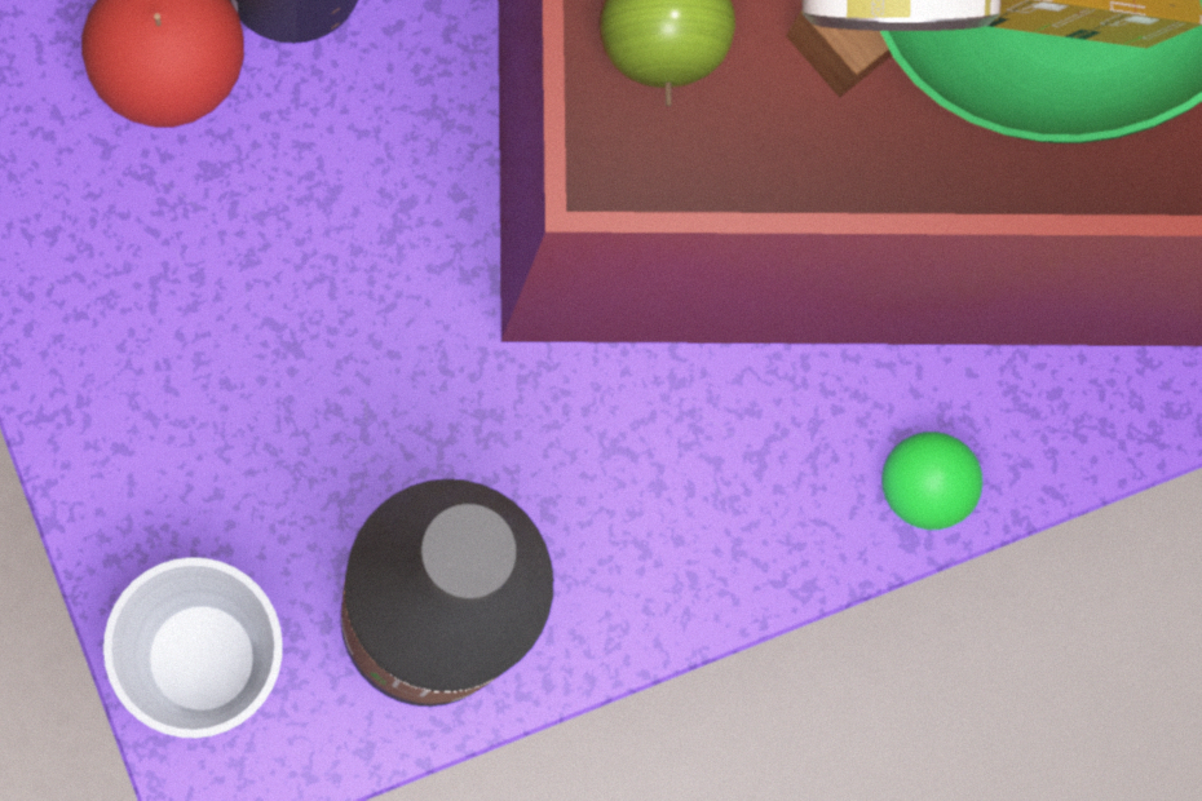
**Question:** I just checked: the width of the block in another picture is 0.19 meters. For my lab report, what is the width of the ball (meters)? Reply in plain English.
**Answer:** Somewhere near 0.042 meters.

